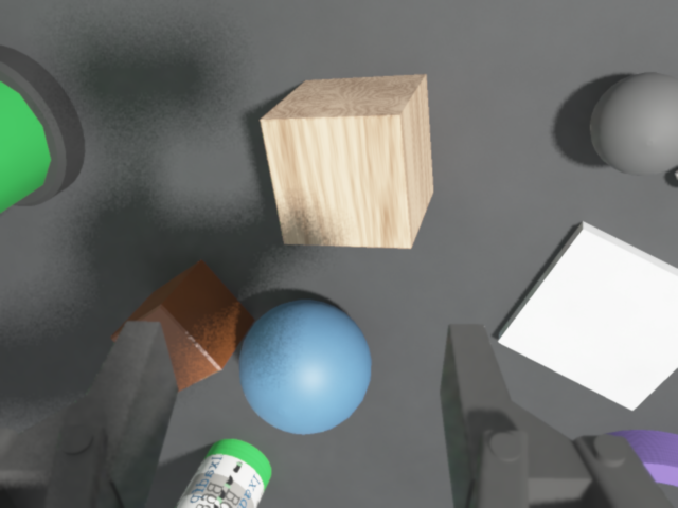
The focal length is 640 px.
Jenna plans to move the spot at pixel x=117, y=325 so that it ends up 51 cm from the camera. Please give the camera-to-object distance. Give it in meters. I'd say 0.434 m.
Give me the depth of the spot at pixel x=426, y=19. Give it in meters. It's roughly 0.276 m from the lens.
